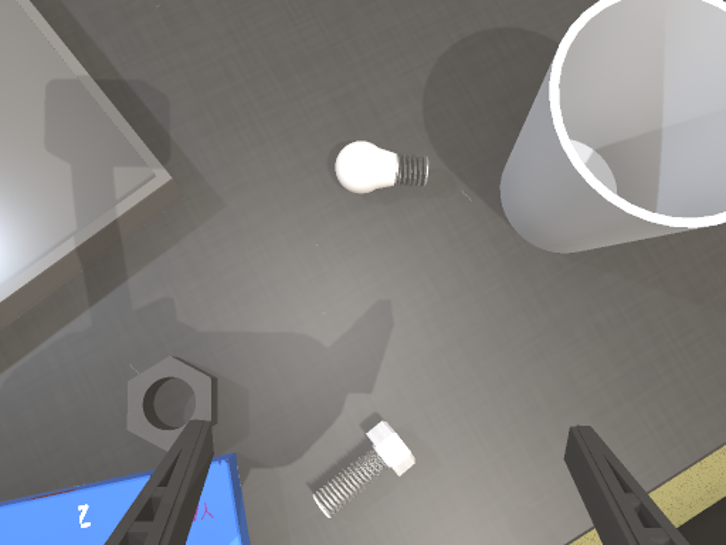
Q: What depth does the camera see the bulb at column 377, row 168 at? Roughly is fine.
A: 26 centimeters
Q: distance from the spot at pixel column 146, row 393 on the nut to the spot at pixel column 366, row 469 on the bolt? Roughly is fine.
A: 9 centimeters
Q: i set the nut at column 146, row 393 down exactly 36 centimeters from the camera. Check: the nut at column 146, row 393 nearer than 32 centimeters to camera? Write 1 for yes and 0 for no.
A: 0
